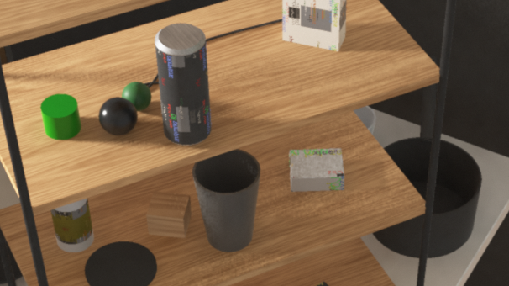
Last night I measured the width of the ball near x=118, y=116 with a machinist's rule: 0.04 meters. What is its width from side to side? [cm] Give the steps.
True span = 4.0 cm, as given
So the width is 4.0 cm.
